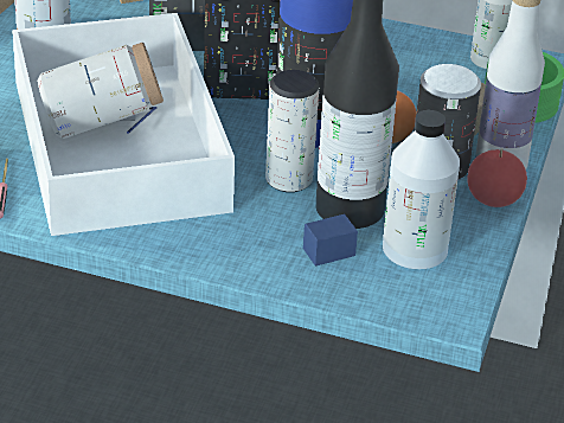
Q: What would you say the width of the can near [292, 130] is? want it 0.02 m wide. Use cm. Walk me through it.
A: Depth ≈ 172.9 cm
Edge pixels: (268, 130), (316, 132)
Size in pixels = √((316 − 268)² + (132 − 130)²) = 48 px
Focal length ≈ 1590 px
Real size = depth × size in pixels / focal length = 172.9 × 48 / 1590 = 5.2 cm
